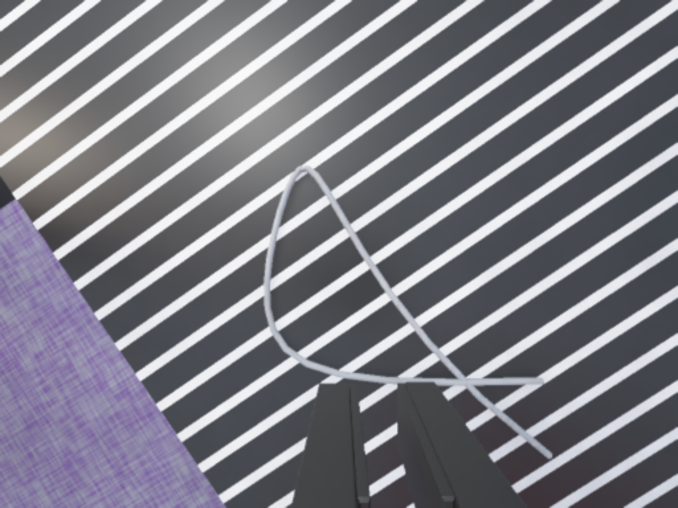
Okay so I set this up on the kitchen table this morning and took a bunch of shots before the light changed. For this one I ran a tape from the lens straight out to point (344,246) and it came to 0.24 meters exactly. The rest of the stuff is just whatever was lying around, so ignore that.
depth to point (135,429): 0.25 meters
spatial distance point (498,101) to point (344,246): 0.16 meters
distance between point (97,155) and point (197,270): 0.123 meters
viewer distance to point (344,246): 0.24 meters
